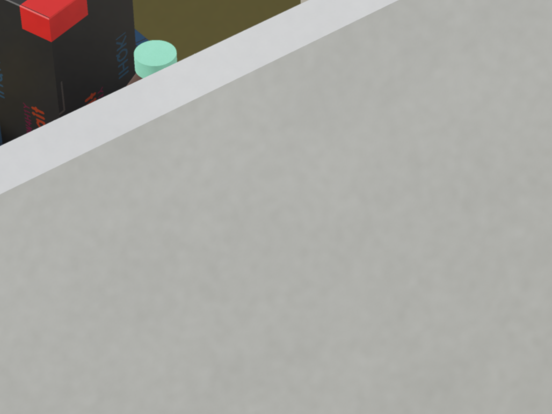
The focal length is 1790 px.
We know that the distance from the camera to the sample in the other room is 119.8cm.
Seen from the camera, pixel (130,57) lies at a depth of 140.2cm.
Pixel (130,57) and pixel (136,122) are 82cm apart.
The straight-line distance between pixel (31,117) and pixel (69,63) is 6.6cm.
